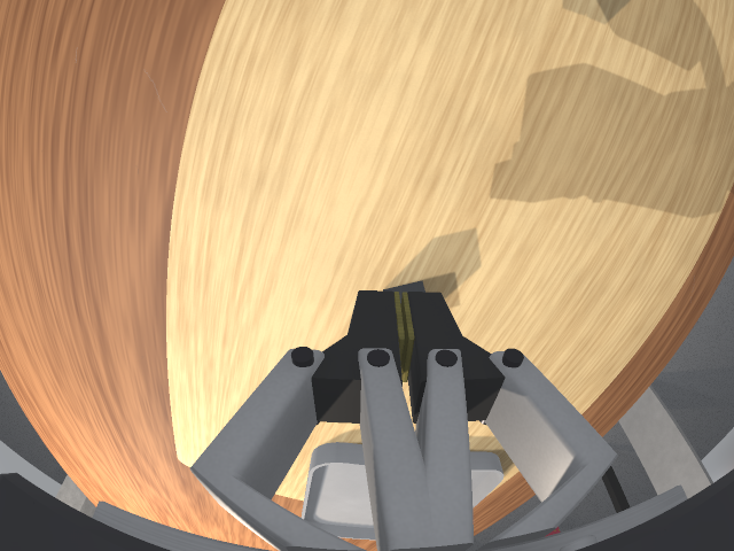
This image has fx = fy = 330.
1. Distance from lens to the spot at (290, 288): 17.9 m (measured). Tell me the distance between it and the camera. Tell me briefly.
17.9 m can't be right. It looks like about 17.9cm.
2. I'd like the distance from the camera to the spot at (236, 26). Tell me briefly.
Maybe 11.4cm.
